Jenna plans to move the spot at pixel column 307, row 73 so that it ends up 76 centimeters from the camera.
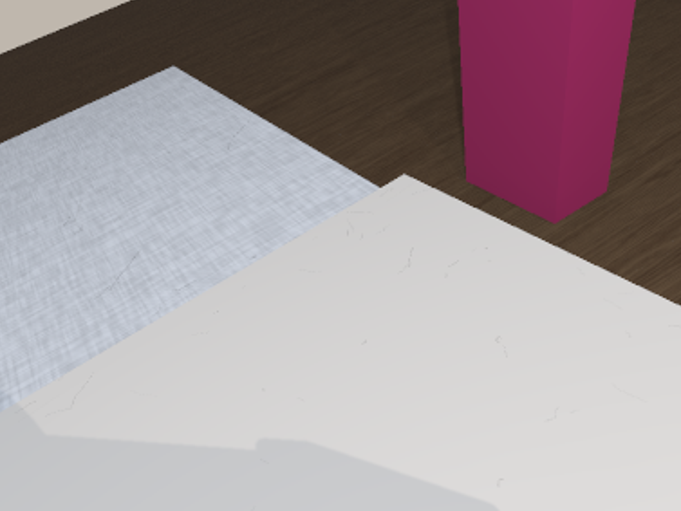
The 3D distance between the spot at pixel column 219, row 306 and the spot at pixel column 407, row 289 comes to 7.1 centimeters.
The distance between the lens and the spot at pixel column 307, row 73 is 224.4 centimeters.
